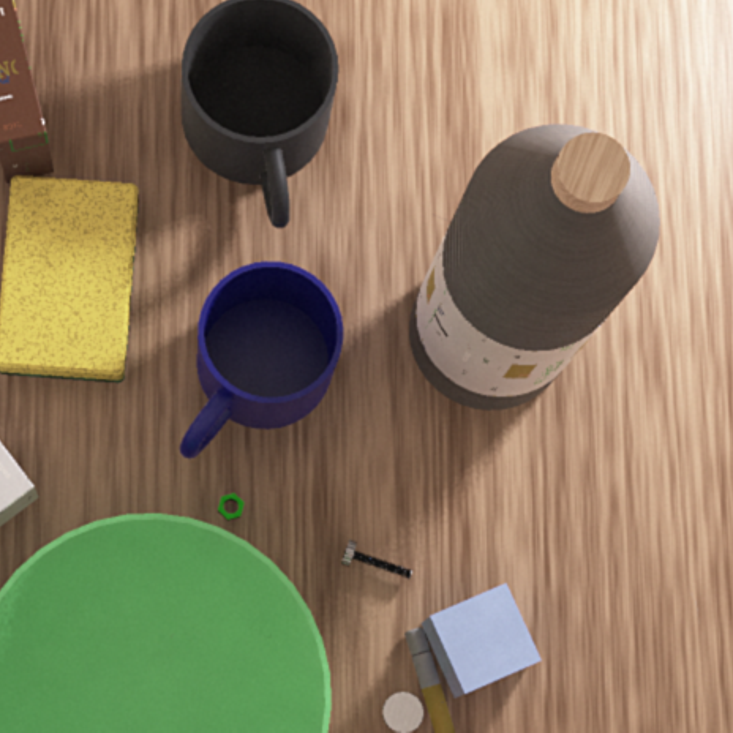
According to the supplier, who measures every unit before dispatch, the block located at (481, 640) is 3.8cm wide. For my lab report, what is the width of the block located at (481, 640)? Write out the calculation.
Actual size = 3.8 cm (given)
No estimate is needed, so the answer is 3.8 cm.
